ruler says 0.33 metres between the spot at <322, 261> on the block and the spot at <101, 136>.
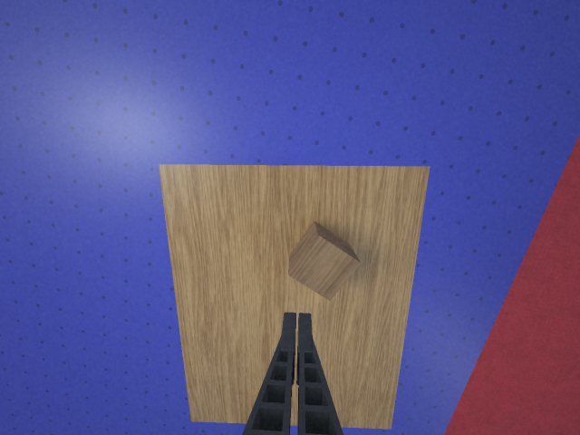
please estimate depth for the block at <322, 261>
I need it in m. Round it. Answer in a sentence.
It's 0.28 metres away.

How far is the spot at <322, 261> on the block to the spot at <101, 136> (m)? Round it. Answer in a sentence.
I get 0.33 metres.

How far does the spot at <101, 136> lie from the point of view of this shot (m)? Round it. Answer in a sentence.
The depth is 0.32 metres.

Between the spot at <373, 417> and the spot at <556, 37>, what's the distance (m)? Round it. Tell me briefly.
0.6 metres

